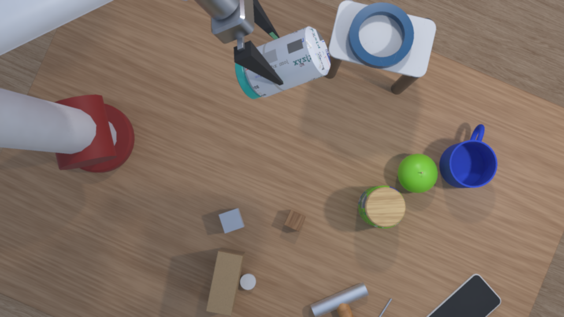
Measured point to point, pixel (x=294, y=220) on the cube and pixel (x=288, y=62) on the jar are 41.9 cm apart.
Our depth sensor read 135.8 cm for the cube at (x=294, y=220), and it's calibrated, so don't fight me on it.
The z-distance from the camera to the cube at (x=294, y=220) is 135.8 cm.
